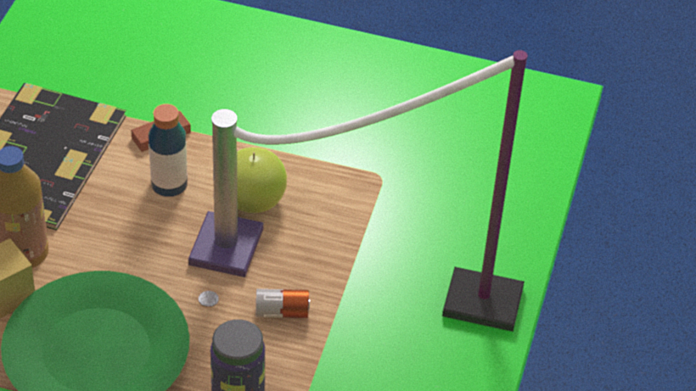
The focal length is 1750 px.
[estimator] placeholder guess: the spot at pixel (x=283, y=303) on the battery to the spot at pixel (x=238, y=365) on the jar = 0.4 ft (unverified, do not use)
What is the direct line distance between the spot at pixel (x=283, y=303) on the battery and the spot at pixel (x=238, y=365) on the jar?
0.5 ft.
